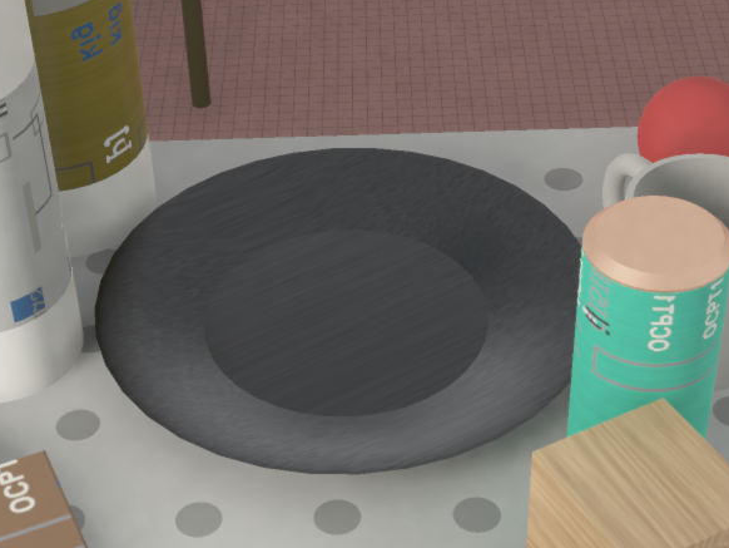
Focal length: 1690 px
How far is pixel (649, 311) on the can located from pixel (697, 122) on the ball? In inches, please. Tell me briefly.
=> Around 9.3 inches, point to point.
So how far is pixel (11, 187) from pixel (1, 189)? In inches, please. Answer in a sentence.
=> It comes to 0.2 inches.
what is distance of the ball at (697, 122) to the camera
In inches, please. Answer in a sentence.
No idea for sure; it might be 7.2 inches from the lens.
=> It's roughly 31.7 inches from the lens.
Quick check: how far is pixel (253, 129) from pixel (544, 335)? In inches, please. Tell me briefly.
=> Approximately 66.2 inches.
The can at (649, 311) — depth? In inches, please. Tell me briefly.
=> Around 23.3 inches.
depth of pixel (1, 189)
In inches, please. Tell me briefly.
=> 26.6 inches, roughly.
